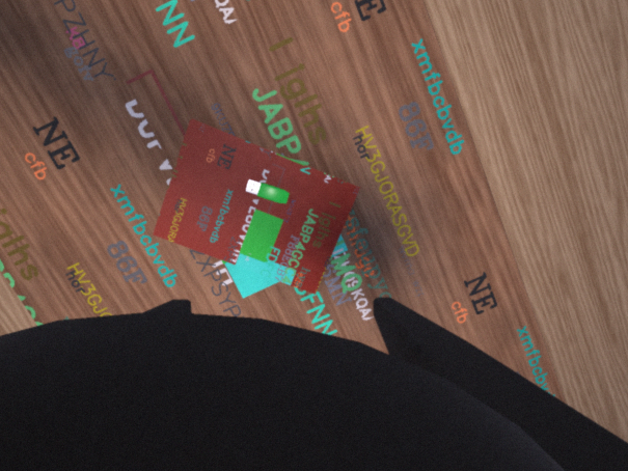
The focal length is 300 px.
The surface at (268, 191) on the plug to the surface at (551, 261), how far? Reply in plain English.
Close to 110 cm.

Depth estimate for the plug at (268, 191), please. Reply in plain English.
About 29 cm from the camera.

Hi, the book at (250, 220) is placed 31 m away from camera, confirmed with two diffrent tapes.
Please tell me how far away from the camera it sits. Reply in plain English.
About 31 cm, going by the photo. Is 31 m a typo?

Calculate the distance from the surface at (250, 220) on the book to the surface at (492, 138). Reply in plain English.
92 cm

